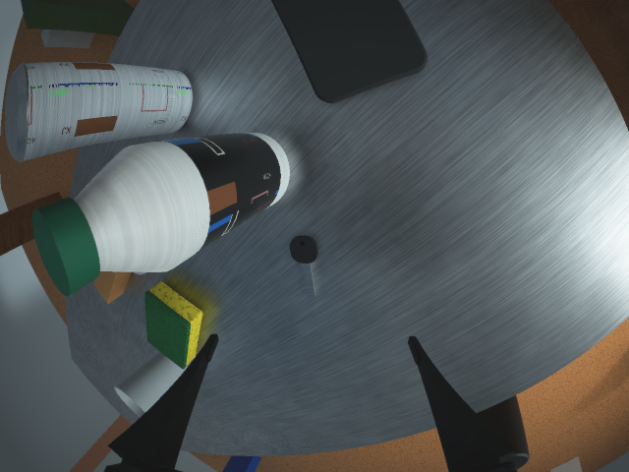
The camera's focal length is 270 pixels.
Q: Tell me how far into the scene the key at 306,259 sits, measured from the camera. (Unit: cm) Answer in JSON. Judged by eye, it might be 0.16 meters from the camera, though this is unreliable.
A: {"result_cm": 19.2}
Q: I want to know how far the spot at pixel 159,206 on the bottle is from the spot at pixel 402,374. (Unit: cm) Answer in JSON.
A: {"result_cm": 23}
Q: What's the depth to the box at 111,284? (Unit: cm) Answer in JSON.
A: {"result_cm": 25.5}
